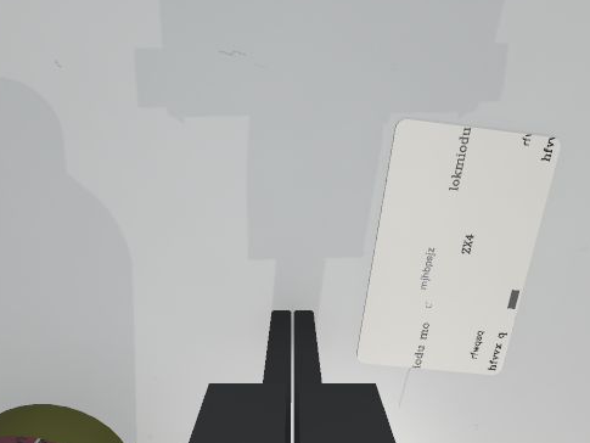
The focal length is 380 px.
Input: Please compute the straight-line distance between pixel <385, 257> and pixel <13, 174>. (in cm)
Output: 12.3 centimetres
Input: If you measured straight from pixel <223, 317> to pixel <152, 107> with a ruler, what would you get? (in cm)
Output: 7.3 centimetres
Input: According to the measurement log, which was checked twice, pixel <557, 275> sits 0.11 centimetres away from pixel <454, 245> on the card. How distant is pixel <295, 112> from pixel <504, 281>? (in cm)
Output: 9.2 centimetres
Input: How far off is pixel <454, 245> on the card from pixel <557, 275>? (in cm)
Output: Roughly 4 centimetres. The 0.11 centimetres figure must have the wrong number or unit.
